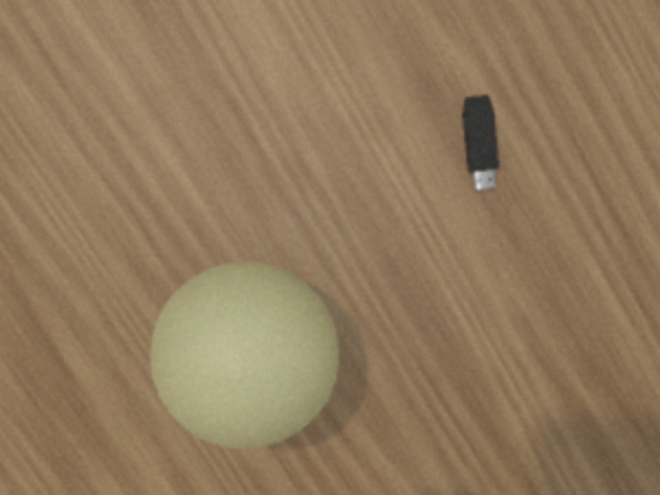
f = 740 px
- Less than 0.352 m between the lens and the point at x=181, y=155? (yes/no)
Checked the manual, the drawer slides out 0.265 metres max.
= Yes.
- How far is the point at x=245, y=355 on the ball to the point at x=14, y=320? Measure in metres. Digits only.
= 0.119
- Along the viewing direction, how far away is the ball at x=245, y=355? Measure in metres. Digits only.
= 0.234
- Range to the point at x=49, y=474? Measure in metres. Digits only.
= 0.303
